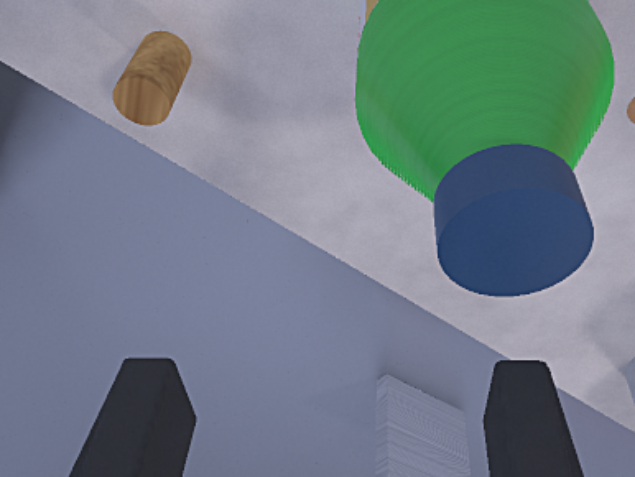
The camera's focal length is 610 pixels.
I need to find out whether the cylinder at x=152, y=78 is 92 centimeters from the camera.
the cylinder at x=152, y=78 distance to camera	24.9 centimeters
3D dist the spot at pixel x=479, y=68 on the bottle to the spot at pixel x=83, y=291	153.1 centimeters
